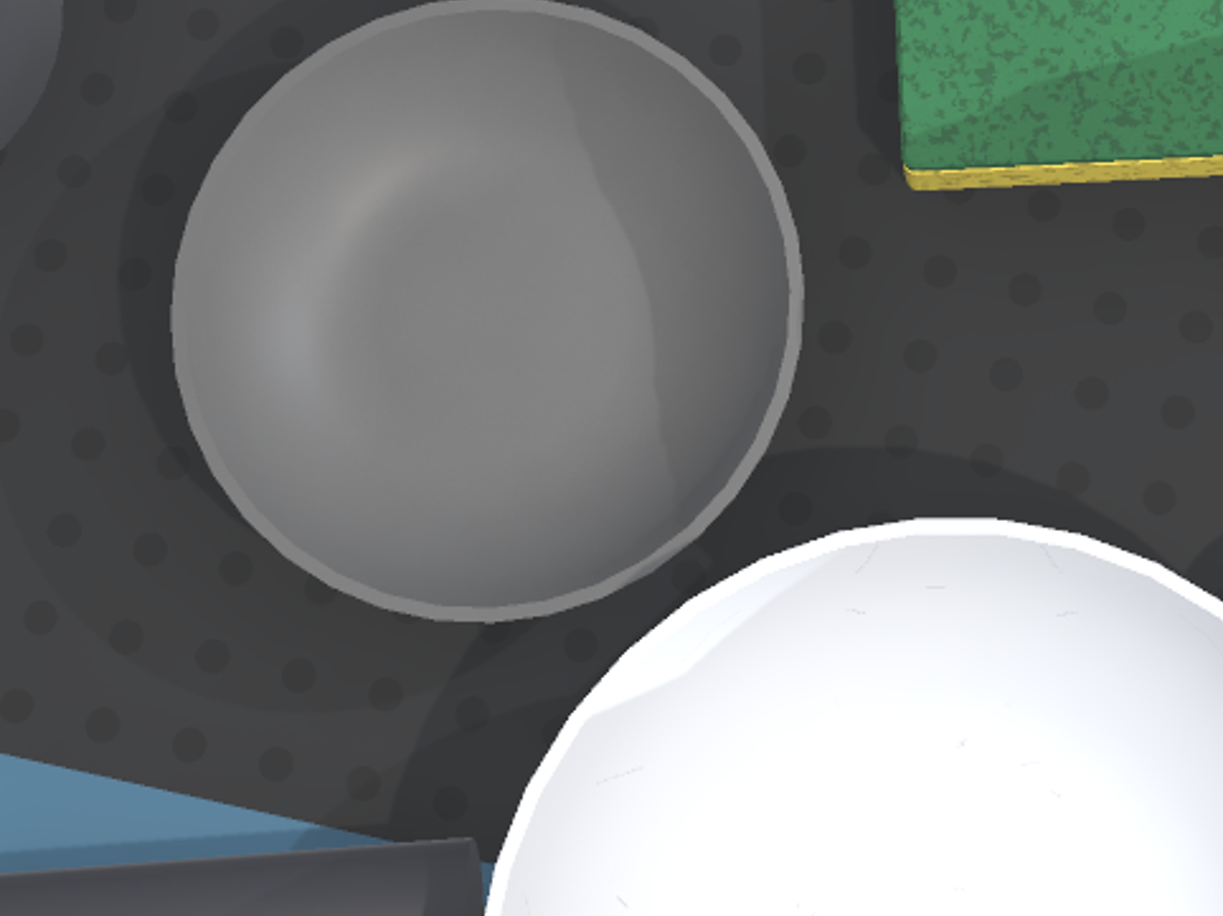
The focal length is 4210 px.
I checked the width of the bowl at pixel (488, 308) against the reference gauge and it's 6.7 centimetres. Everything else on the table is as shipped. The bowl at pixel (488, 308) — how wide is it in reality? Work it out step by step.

Actual span ≈ 6.7 cm, as given
There's nothing to calculate: the width is 6.7 cm.
